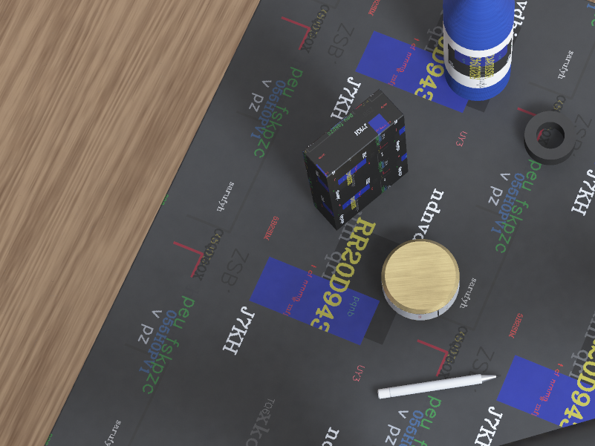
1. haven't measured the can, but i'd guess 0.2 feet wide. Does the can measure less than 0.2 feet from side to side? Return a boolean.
false
